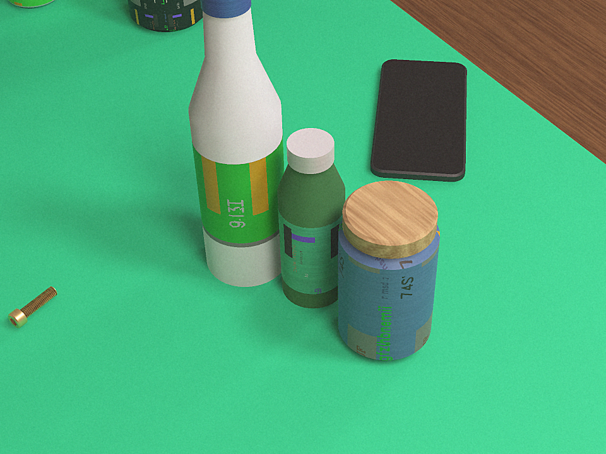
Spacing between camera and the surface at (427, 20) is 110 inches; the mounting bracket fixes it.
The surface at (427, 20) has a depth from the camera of 110 inches.
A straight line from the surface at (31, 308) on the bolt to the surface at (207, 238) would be 7 inches long.
